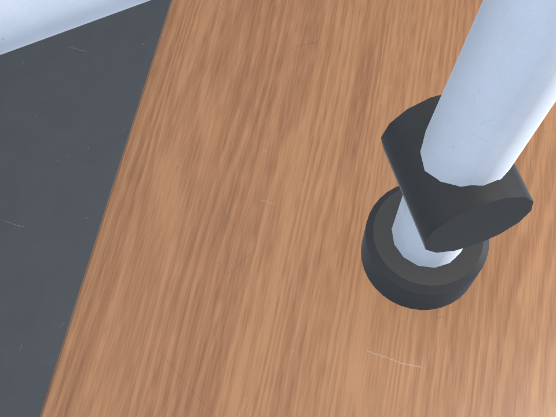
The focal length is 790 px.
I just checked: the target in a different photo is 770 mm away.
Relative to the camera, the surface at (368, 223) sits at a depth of 451 mm.
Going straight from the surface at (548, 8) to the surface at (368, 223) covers 220 mm.
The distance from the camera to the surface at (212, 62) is 536 mm.
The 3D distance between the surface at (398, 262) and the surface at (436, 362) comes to 64 mm.
